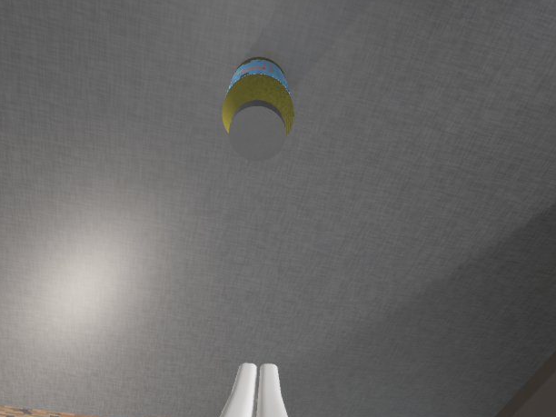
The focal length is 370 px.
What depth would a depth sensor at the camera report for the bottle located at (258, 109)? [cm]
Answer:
19 cm
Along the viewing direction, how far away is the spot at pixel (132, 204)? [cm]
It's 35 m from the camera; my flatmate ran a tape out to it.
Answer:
I think there's been a mix-up: it looks like 35 cm, not 35 m.
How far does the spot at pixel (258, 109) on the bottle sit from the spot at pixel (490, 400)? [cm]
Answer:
56 cm
